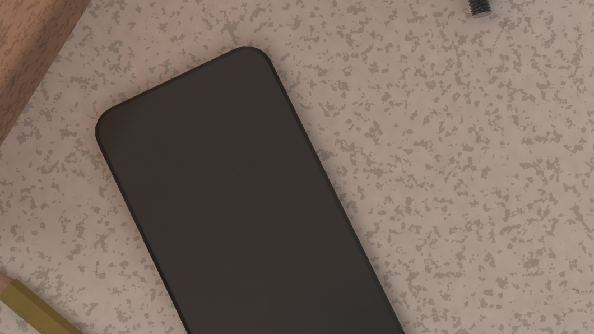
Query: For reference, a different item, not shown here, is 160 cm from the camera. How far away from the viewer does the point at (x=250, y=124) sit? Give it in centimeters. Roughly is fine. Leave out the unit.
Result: 51
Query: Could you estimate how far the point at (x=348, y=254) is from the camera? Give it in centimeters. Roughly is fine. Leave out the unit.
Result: 51
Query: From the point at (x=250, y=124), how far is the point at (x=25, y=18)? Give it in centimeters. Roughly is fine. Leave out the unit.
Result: 10
